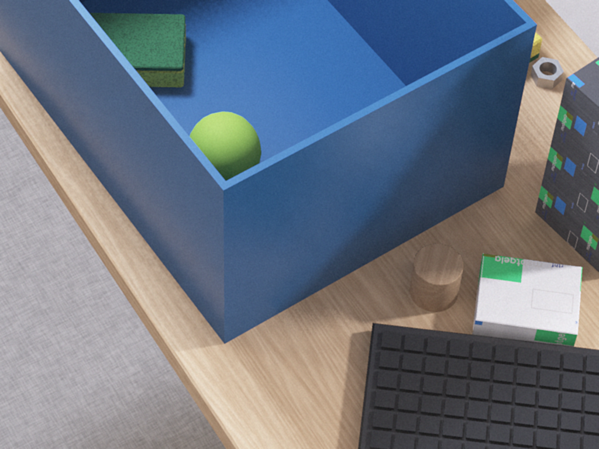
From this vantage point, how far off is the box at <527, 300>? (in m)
1.5
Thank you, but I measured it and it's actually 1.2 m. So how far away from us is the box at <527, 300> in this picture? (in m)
1.2
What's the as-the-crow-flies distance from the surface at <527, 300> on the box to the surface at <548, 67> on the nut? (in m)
0.2
